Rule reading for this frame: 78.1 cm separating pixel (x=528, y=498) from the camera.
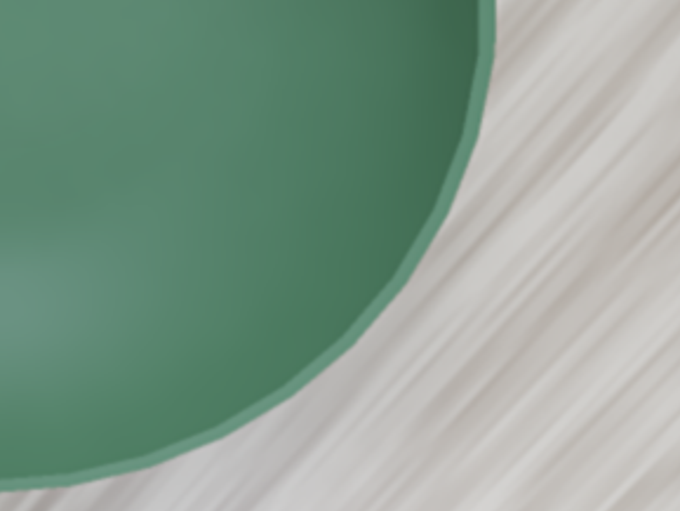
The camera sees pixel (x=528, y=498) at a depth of 78.1 cm.
